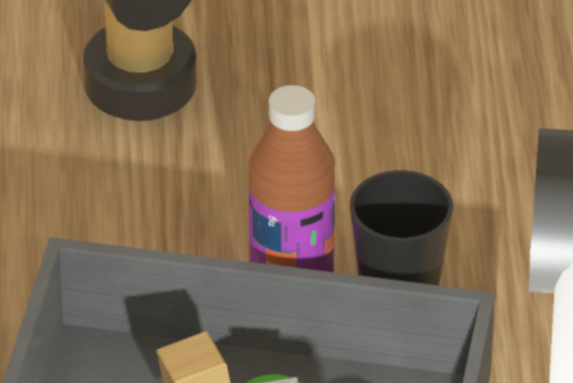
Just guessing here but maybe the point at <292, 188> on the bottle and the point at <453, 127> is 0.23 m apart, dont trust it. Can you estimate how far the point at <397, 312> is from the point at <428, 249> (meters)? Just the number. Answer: 0.05
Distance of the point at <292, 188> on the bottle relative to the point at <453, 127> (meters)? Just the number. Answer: 0.27
